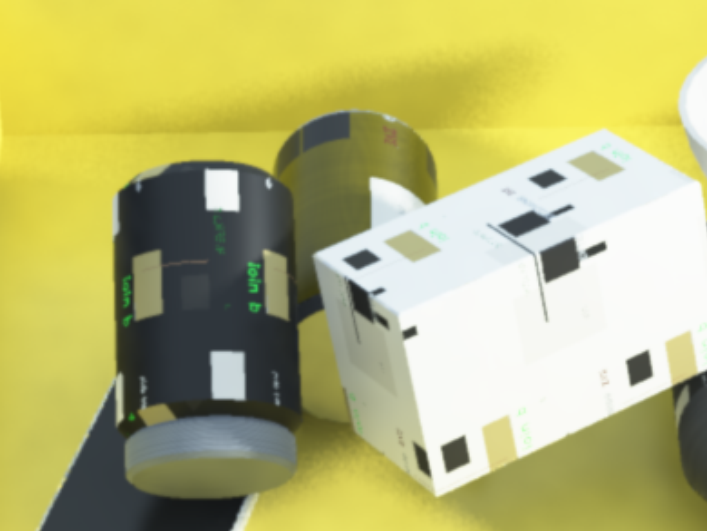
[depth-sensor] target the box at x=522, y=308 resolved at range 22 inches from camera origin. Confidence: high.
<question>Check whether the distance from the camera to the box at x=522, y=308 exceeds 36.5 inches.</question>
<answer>no</answer>
